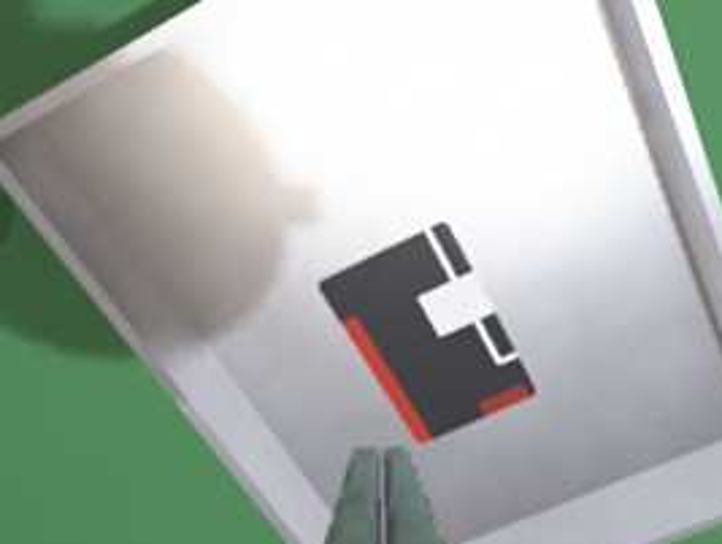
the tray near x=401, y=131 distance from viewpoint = 24 cm
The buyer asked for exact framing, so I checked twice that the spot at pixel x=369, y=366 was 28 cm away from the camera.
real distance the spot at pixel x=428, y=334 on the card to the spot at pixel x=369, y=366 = 3 cm
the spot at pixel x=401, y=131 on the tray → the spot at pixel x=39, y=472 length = 21 cm
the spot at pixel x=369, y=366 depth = 28 cm
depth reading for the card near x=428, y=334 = 27 cm
